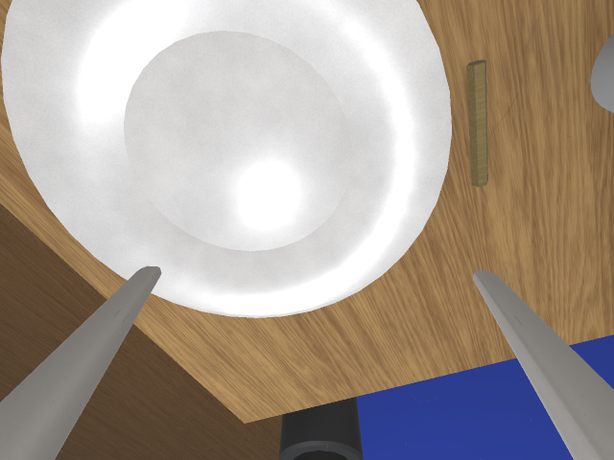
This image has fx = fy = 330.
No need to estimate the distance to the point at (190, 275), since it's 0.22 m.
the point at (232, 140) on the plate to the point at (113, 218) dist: 0.09 m.
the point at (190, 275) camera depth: 0.22 m.
